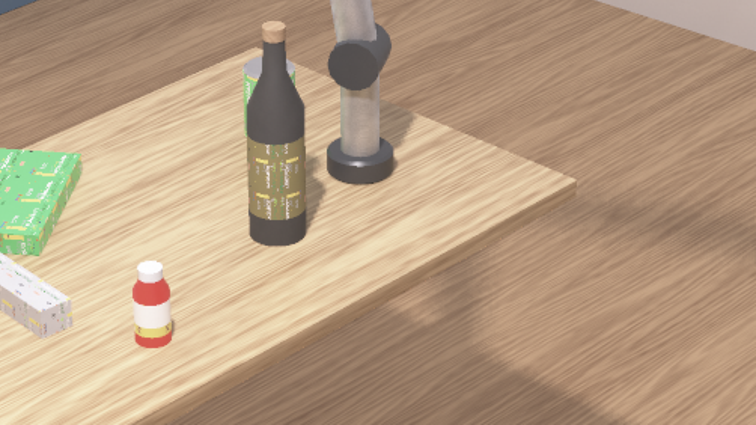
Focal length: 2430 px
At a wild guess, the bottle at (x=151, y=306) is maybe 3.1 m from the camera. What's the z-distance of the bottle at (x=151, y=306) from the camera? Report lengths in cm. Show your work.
Real size ≈ 4.4 cm
Edges: (133, 305), (169, 303)
Size in pixels = √((169 - 133)² + (305 - 303)²) = 36 px
Distance from the camera = focal length · real size / size in pixels = 2430 · 4.4 / 36 = 297.0 cm
